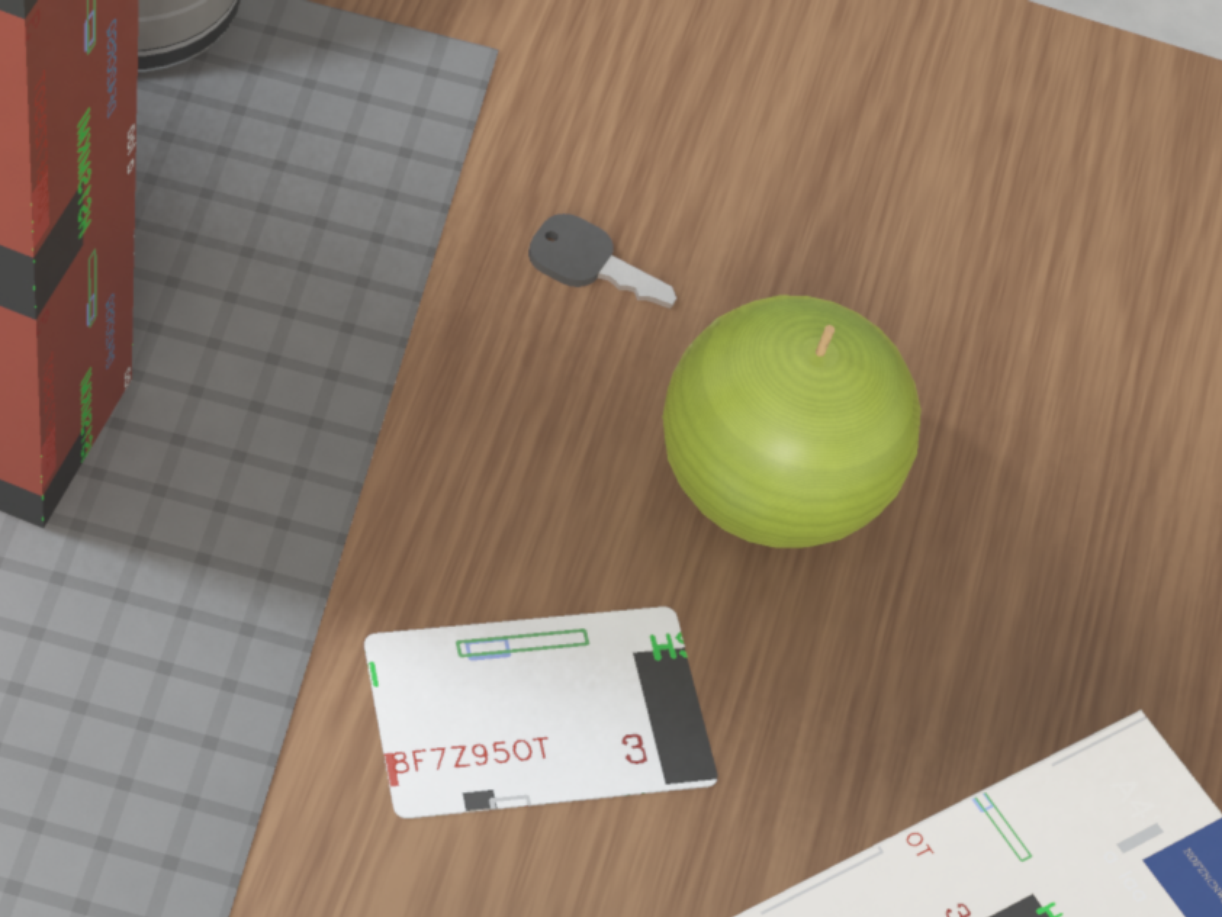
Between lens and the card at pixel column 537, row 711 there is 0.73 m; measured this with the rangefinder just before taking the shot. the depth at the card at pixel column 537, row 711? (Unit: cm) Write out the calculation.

Depth ≈ 73.0 cm, as given
There's nothing to calculate: the depth is 73.0 cm.
